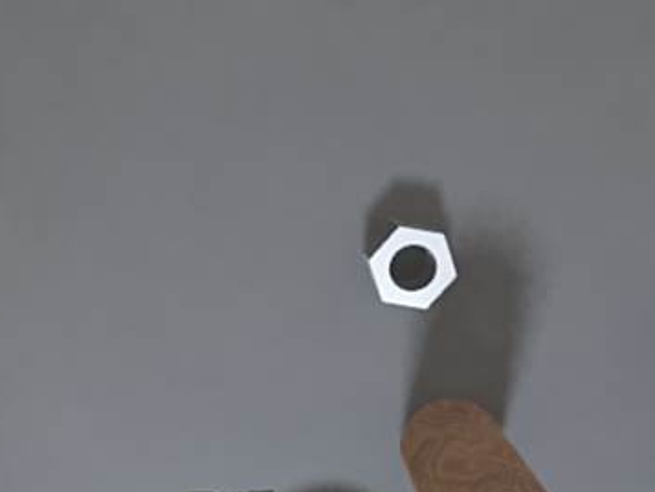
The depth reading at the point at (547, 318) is 24.6 centimetres.
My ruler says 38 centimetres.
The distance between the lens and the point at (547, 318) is 38 centimetres.
